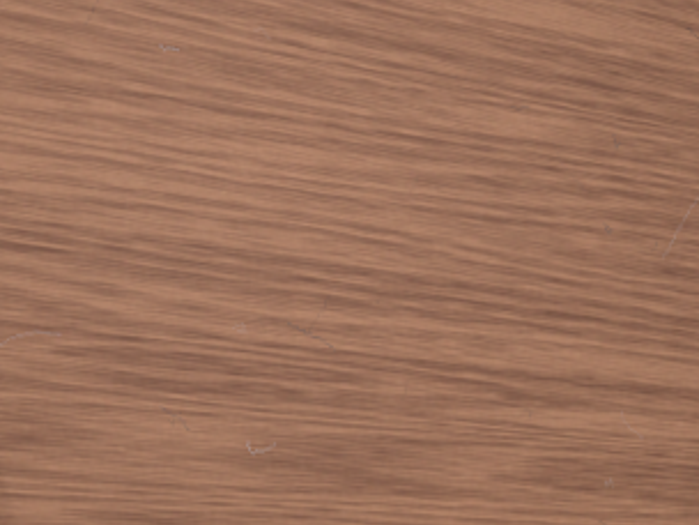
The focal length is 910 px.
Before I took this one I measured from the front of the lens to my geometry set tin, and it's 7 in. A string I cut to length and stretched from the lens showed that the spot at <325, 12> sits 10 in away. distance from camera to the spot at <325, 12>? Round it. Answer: 10 in
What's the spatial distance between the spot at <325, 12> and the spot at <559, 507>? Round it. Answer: approximately 7 in
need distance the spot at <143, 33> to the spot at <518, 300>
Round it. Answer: approximately 5 in
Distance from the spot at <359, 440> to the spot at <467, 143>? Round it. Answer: approximately 4 in
